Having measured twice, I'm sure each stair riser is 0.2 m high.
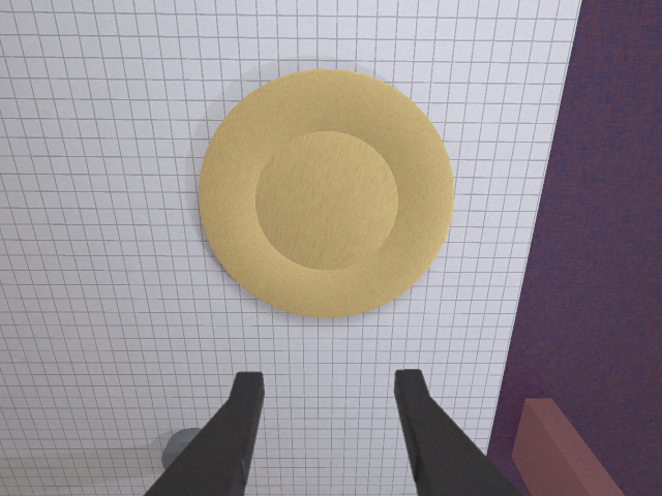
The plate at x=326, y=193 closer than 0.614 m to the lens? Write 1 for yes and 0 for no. 1
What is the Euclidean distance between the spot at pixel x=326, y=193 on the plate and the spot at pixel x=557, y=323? 1.334 m
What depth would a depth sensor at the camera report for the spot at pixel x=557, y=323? 1.402 m
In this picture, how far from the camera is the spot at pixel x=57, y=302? 0.458 m
